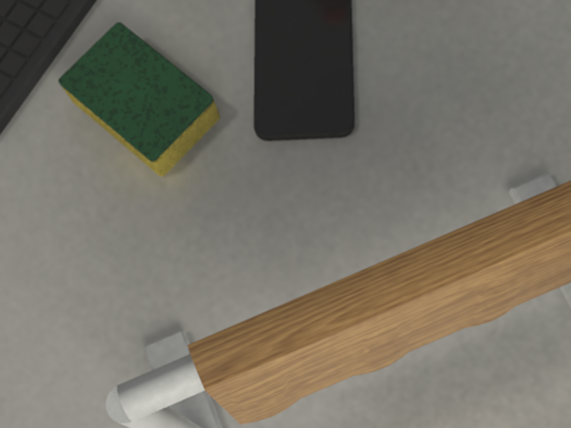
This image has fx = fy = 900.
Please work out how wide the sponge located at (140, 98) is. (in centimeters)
6.7 centimeters
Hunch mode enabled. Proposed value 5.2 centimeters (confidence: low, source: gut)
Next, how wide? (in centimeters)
6.7 centimeters
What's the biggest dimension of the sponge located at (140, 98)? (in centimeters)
10.4 centimeters
